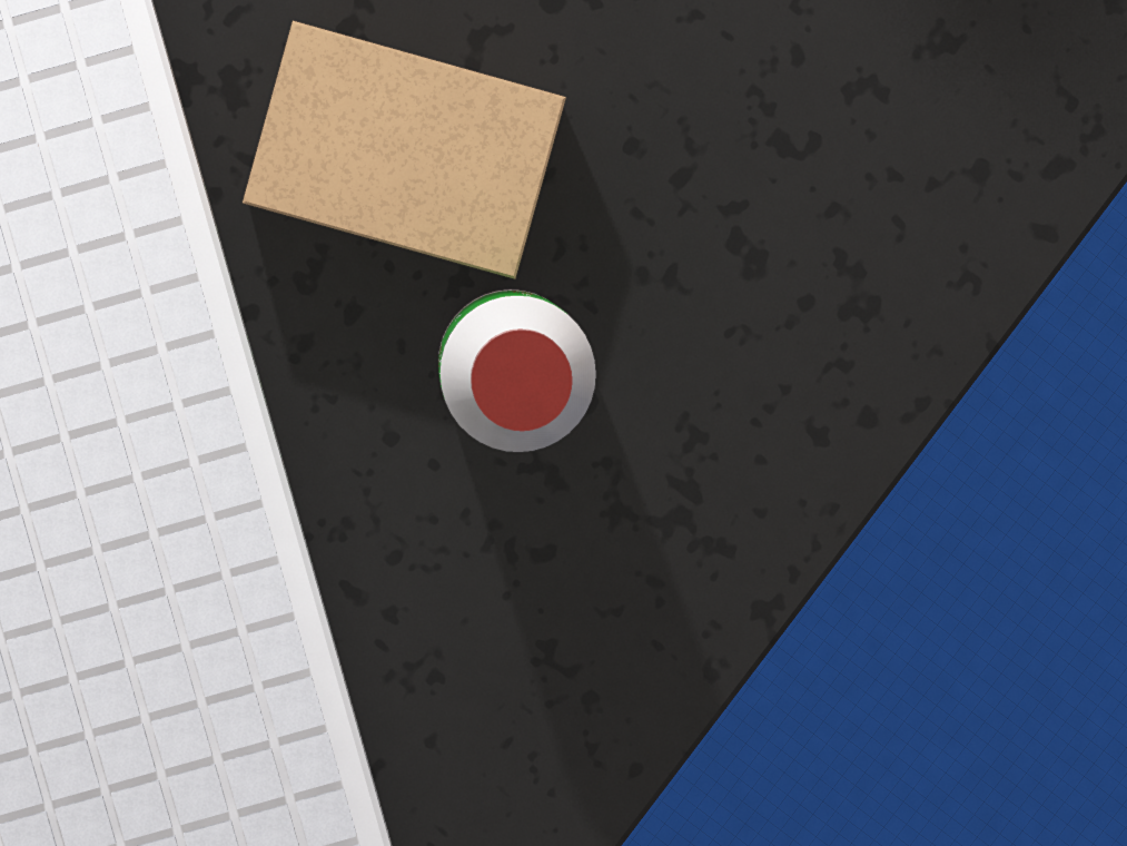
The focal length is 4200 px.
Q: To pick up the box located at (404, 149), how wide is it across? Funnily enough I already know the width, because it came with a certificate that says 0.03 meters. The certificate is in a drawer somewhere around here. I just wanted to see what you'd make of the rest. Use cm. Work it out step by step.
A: Physical size: about 3.0 cm (given)
Answer: 3.0 cm
